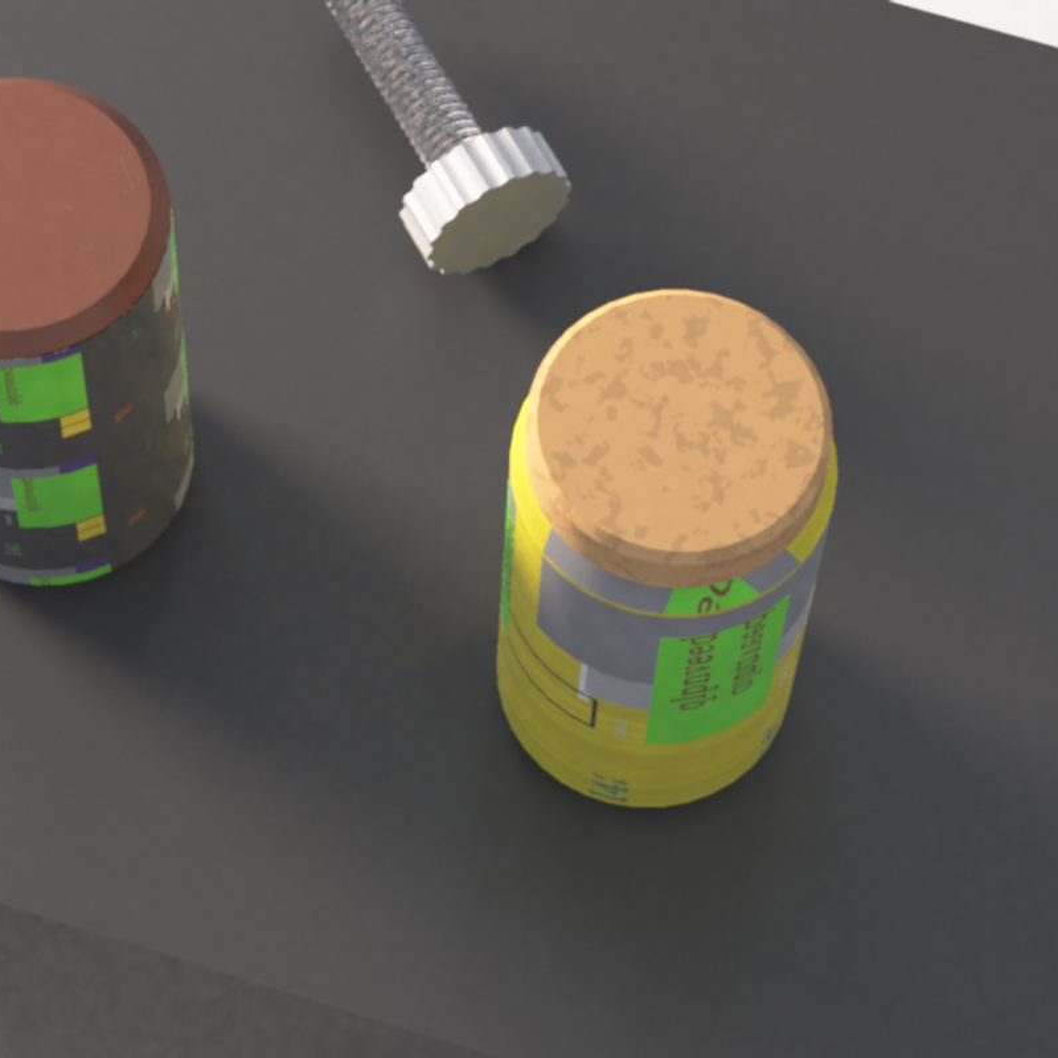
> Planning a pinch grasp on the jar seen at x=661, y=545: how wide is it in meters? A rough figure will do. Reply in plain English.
0.06 m
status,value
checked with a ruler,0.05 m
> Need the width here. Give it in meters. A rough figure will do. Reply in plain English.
0.05 m, going by the figure you gave.
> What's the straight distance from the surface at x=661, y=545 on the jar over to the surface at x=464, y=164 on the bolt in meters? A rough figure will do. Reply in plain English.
Straight line: 0.13 m.
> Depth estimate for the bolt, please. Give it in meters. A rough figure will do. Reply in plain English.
That's 0.75 m.
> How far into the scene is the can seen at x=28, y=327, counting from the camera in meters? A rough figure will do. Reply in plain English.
Depth: 0.66 m.
